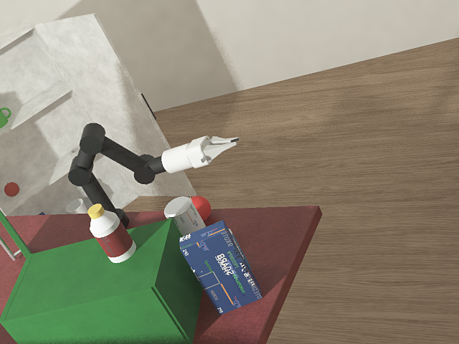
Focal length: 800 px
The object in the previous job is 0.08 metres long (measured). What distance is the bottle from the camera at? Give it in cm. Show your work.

Physical size ~ 12.8 cm
Edges: (92, 205), (127, 259)
Size in the image = sqrt((127 - 92)**2 + (259 - 205)**2) = 64 px
Depth = focal length * physical size / size in the image = 800 * 12.8 / 64 = 160.0 cm
